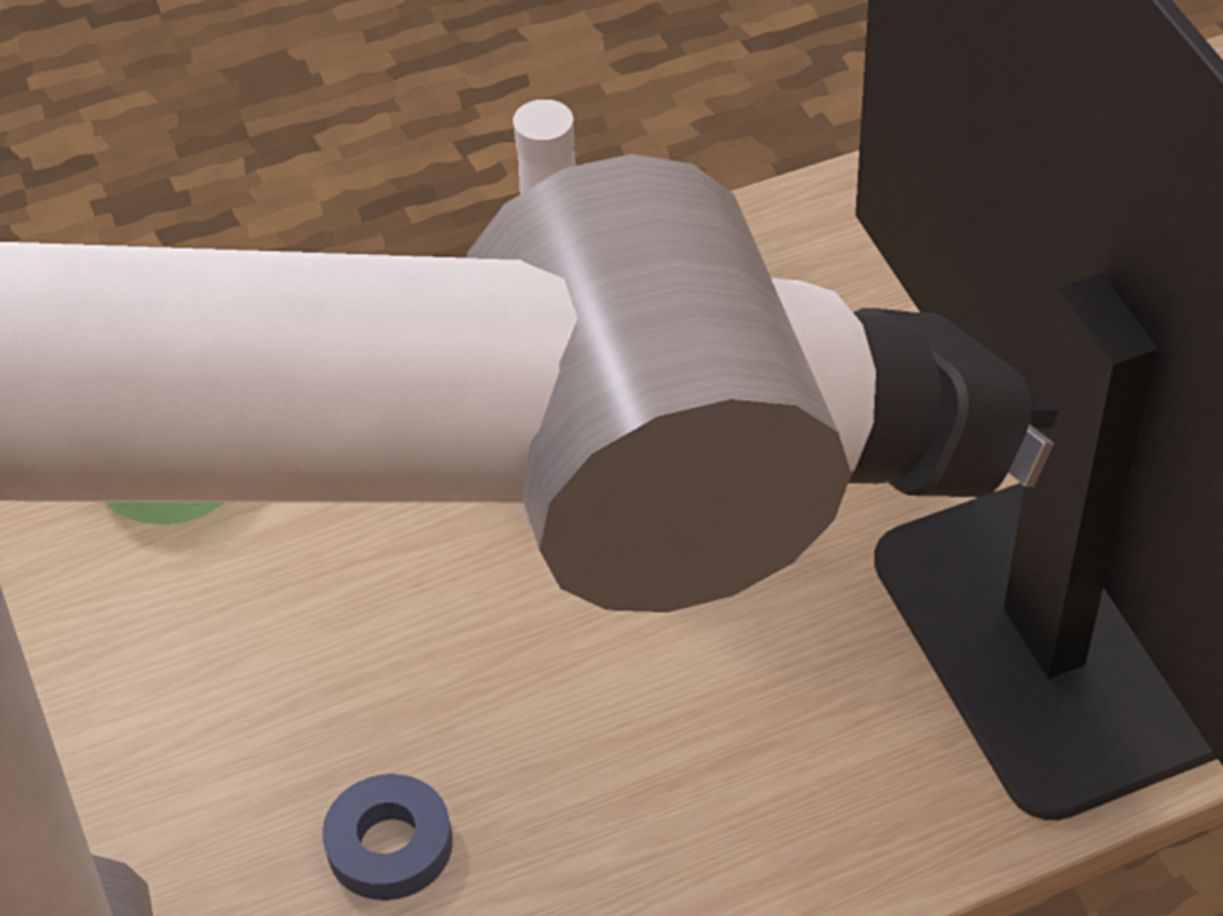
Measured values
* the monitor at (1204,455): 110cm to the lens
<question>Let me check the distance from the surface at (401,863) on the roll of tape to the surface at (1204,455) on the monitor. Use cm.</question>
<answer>49.5</answer>
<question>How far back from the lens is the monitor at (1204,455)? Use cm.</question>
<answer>110</answer>
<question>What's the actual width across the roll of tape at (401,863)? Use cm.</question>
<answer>7</answer>
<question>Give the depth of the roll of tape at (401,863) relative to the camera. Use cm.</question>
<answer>123.1</answer>
